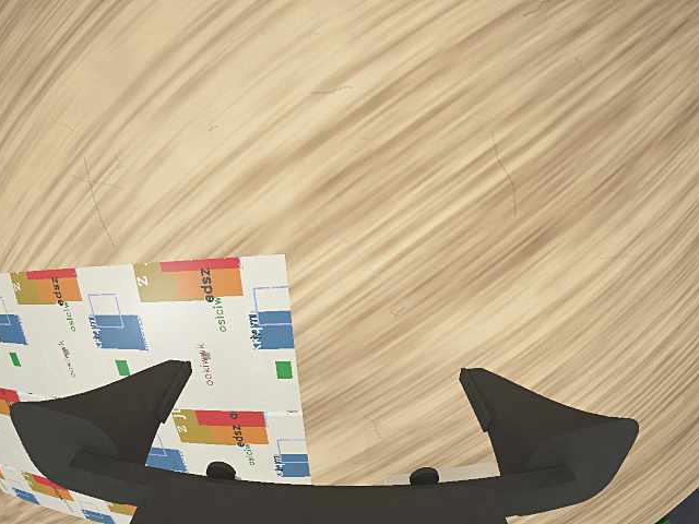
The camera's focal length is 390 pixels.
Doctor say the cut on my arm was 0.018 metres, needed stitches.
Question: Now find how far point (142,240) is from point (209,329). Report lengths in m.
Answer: 0.049

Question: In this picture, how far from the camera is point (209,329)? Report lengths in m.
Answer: 0.165

